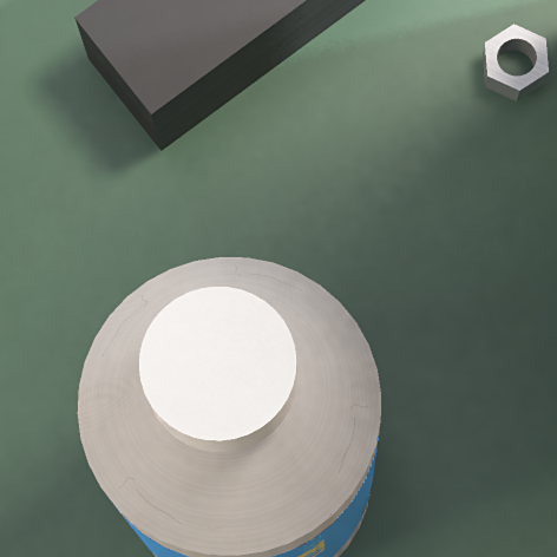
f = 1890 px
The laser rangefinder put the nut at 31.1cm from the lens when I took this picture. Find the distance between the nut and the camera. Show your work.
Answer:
Distance = 31.1 cm (your figure)
Answer: 31.1 cm
